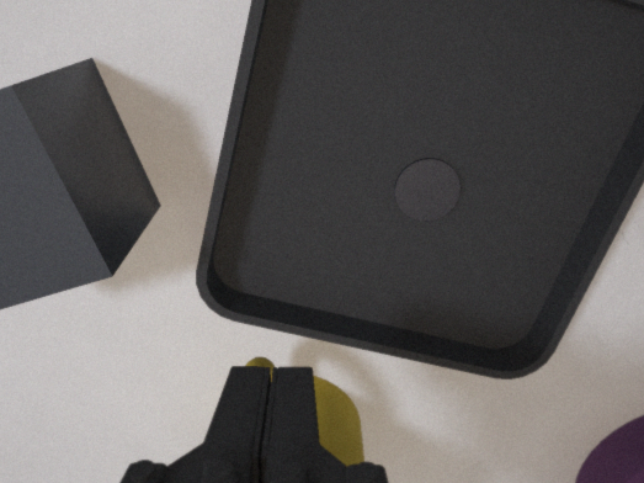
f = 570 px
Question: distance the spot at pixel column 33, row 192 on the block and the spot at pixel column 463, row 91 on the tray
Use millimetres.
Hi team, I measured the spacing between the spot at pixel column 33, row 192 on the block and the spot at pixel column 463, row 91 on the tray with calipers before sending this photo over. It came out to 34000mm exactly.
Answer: 34000mm can't be right. It looks like about 141mm.

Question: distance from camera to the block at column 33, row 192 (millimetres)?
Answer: 155mm

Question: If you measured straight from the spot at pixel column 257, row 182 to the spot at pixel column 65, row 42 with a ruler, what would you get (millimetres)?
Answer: 80mm

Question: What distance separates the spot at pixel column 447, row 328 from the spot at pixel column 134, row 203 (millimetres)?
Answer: 135mm

